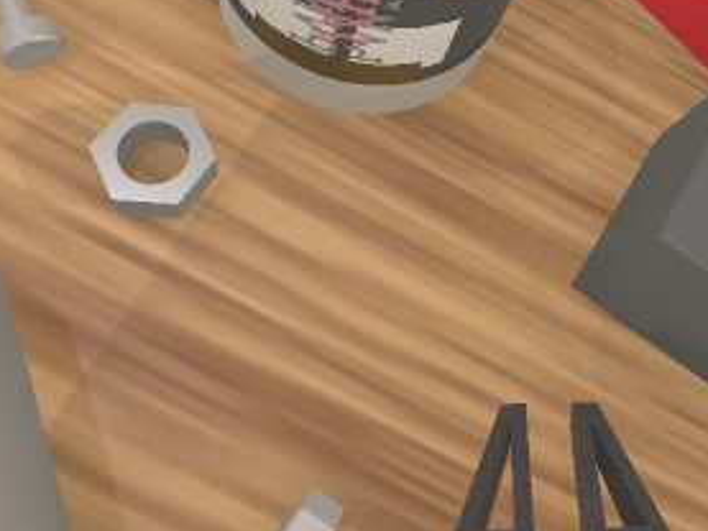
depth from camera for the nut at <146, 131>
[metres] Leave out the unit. 0.166
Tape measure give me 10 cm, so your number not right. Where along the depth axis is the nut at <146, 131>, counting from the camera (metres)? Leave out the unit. 0.1
